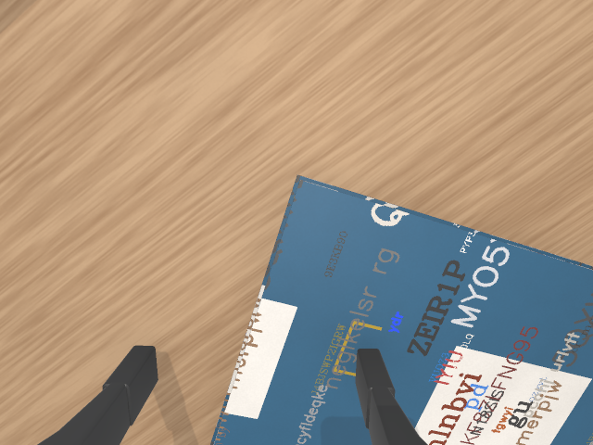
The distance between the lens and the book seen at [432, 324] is 14.6 cm.
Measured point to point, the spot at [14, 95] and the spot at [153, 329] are 9.9 cm apart.
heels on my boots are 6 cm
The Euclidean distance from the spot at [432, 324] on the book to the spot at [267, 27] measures 13 cm.
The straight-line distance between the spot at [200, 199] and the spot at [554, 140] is 14.2 cm.
